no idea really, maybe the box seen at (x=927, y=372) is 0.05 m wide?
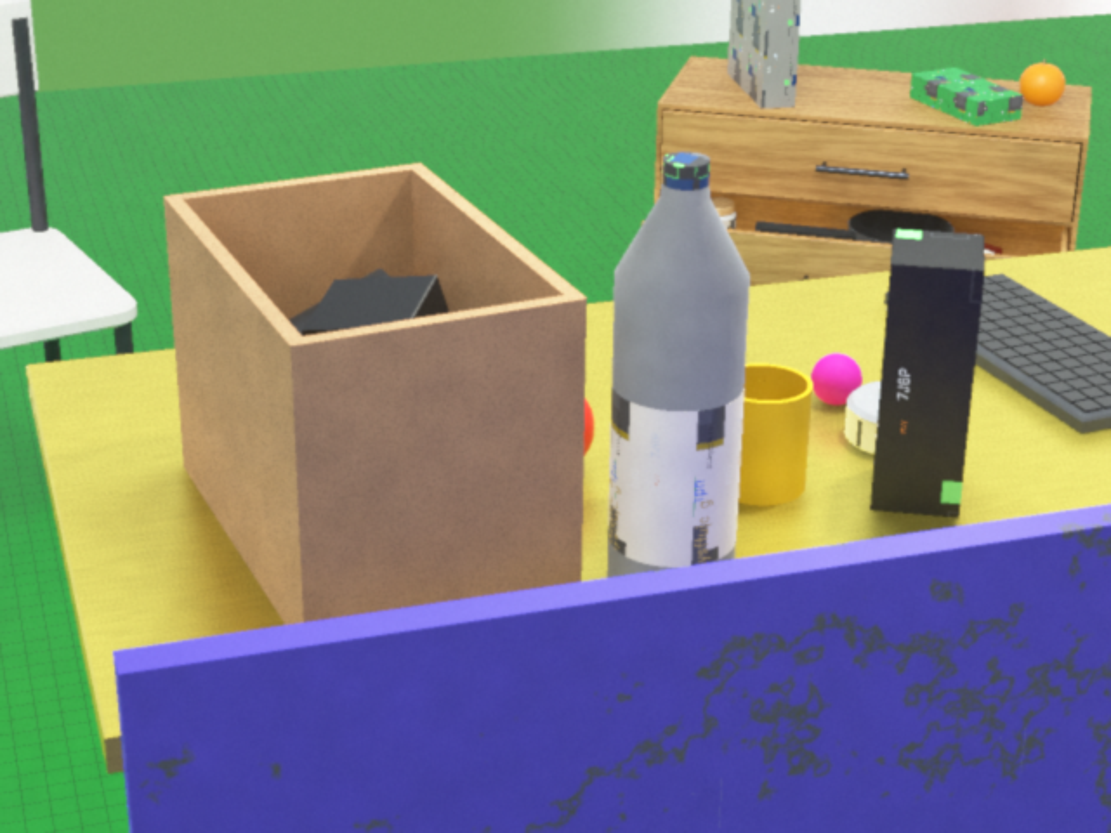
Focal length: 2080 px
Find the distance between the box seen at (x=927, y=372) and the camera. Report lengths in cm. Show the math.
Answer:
Physical size ≈ 6.4 cm
Opposite edges: (883, 369), (973, 376)
Apparent size = √((973 − 883)² + (376 − 369)²) = 90 px
Depth = focal length × physical size ÷ apparent size = 2080 × 6.4 ÷ 90 = 147.9 cm
